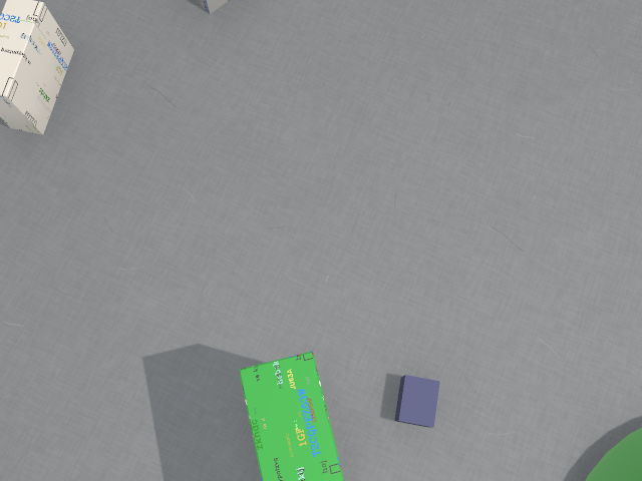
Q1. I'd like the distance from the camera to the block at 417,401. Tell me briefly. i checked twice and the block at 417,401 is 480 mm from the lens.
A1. The answer is 480 mm.

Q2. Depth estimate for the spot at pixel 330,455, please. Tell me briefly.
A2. That's 322 mm.

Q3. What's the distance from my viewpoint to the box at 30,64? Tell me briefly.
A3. The depth is 521 mm.

